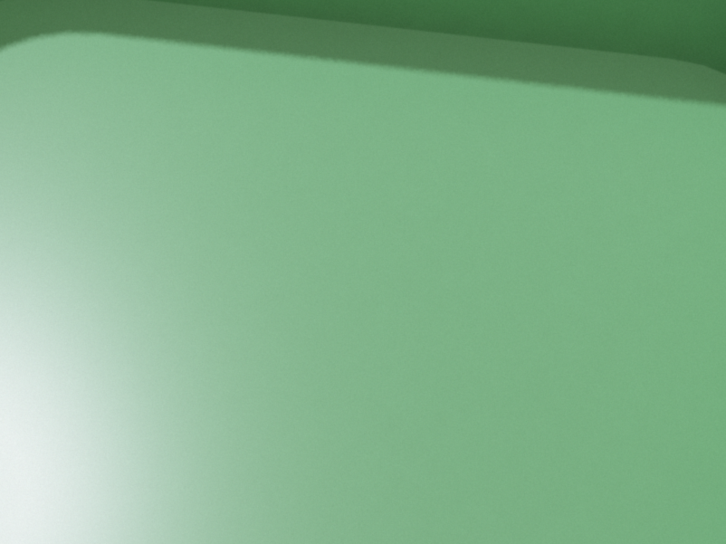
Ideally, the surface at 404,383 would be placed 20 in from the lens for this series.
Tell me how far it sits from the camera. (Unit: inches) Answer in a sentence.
The camera sees the surface at 404,383 at a depth of 14.9 in.
